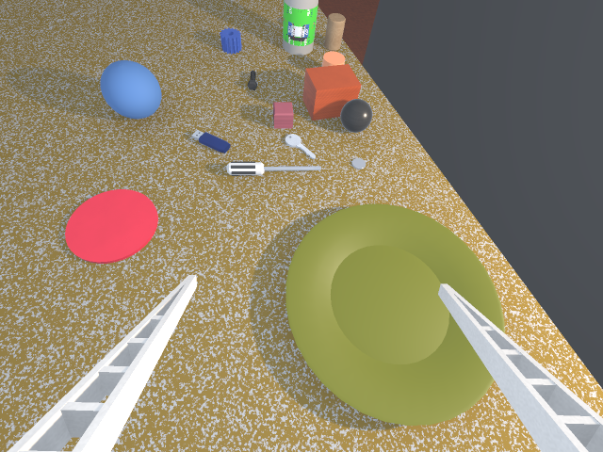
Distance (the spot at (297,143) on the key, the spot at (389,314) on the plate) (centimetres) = 23.8
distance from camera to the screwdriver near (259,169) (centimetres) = 35.5
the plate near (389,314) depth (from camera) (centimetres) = 29.1
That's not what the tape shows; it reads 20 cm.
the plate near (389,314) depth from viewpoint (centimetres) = 20
